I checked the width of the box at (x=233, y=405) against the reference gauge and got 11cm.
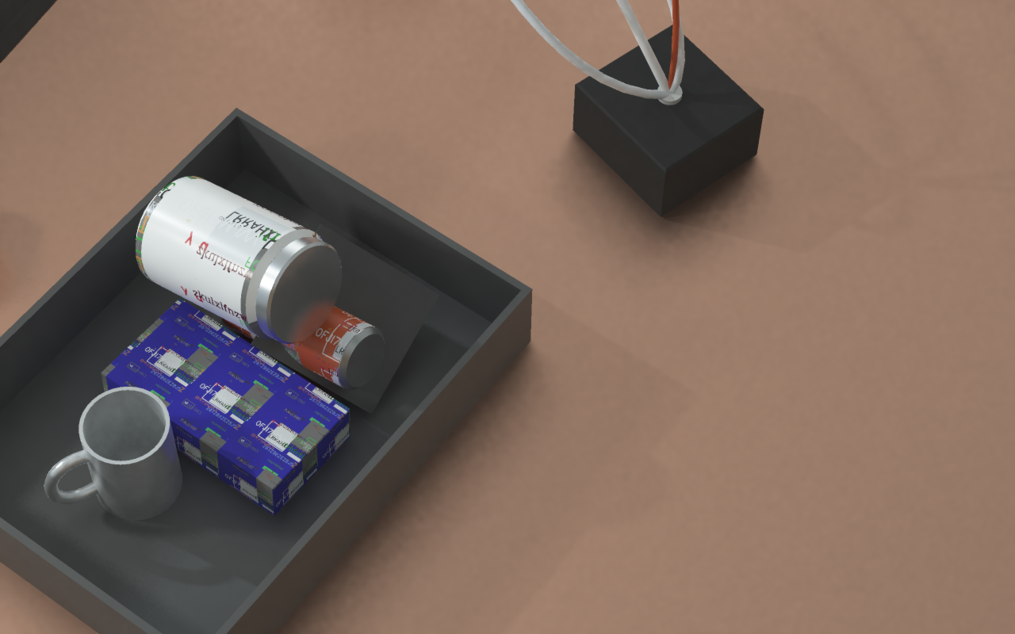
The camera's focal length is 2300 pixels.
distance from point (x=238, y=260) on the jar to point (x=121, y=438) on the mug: 20cm
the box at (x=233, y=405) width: 11cm
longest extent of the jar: 18cm
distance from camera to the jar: 189cm
